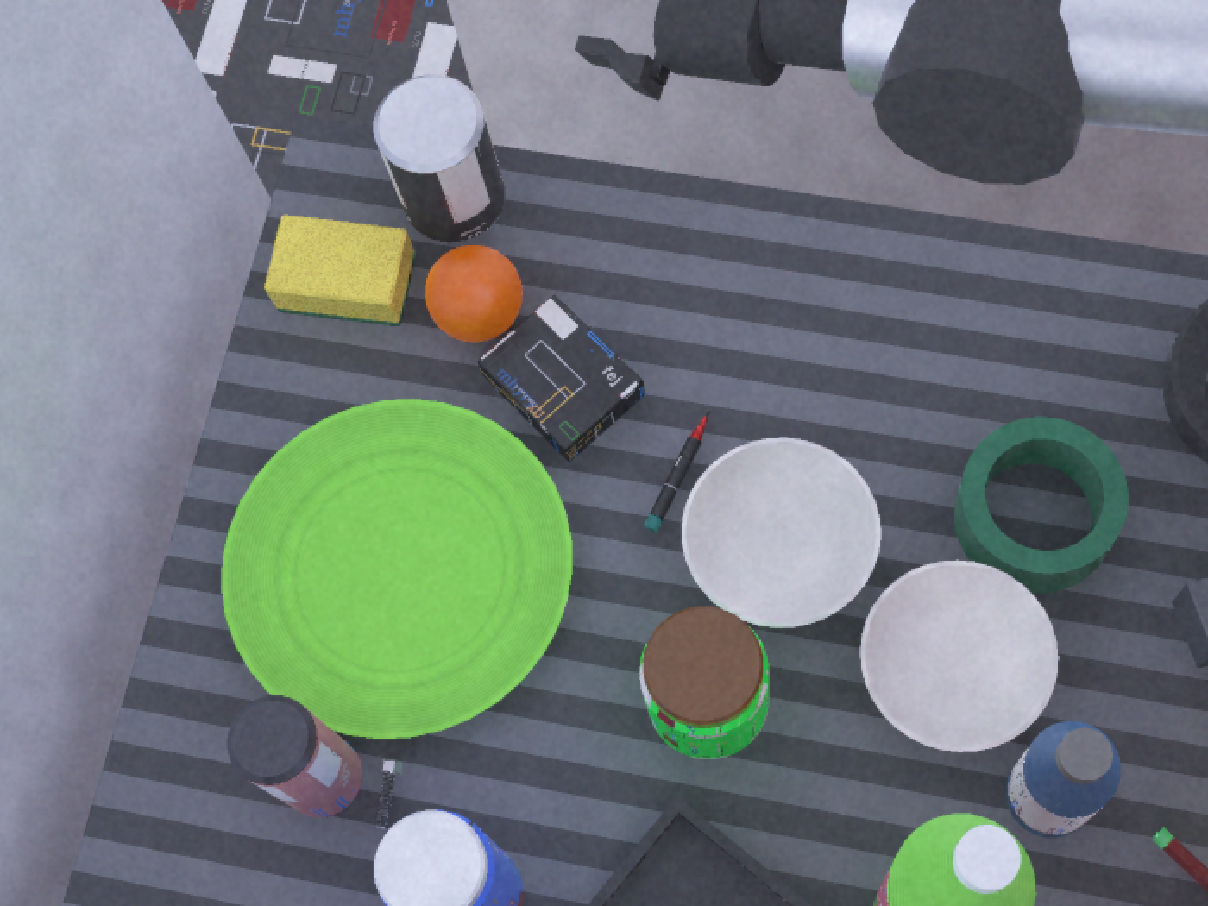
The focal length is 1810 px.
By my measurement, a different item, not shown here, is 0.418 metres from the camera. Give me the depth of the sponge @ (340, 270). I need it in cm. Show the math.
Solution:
Physical size ≈ 9.6 cm
Endpoints: (271, 262), (409, 278)
Size in pixels = sqrt((409 - 271)^2 + (278 - 262)^2) = 139 px
Distance from the camera = focal length * physical size / size in pixels = 1810 * 9.6 / 139 = 125.0 cm
